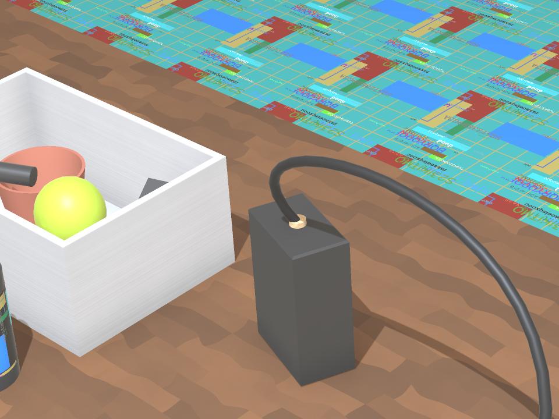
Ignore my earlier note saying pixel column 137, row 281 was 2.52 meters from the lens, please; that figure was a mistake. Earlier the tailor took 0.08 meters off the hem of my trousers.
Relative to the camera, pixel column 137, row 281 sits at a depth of 1.55 meters.
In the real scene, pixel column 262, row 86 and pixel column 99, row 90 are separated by 1.34 meters, point to point.
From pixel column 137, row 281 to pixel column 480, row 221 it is 0.36 meters.
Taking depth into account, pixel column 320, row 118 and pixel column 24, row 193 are 1.59 meters apart.
